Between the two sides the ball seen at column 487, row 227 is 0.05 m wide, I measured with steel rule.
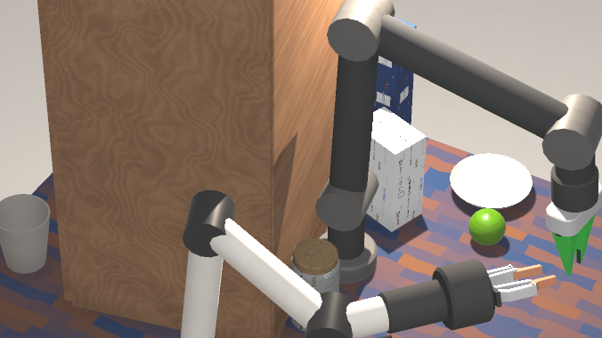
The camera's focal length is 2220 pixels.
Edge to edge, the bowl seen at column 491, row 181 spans 0.11 m.
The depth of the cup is 2.96 m.
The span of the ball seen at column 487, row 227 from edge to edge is 0.05 m.
